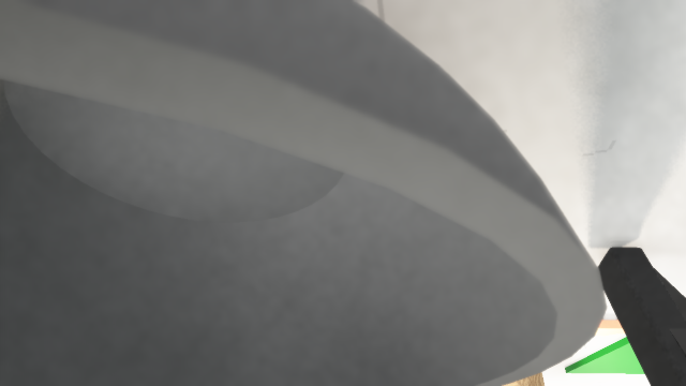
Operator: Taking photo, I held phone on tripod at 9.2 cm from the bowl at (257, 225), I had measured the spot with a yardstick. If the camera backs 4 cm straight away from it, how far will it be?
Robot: 13.2 cm
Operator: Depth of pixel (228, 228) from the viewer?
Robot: 9.3 cm
